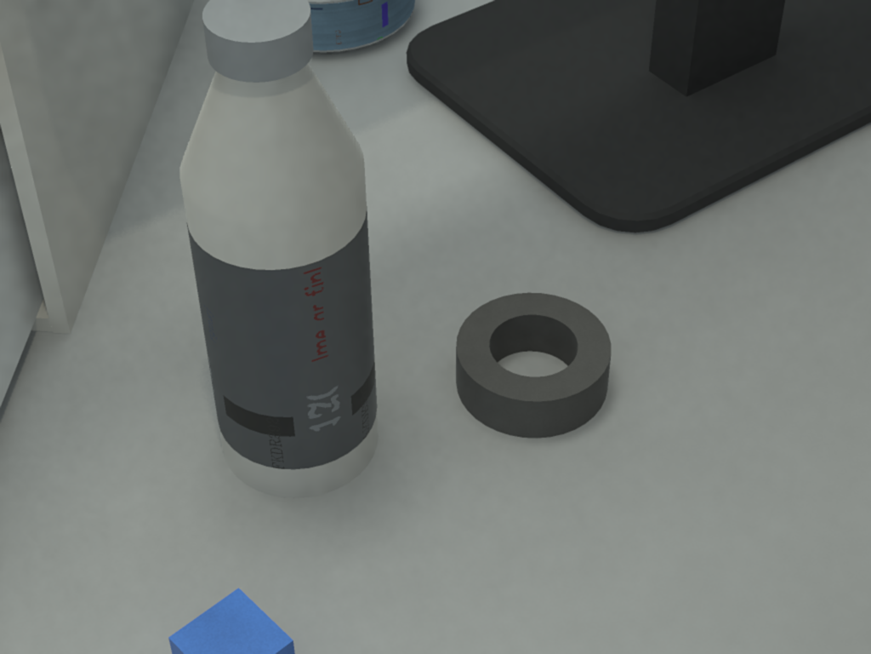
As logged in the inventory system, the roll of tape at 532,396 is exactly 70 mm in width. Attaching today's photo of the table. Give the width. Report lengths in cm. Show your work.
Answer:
Physical size ≈ 7.0 cm (given)
There's nothing to calculate: the width is 7.0 cm.
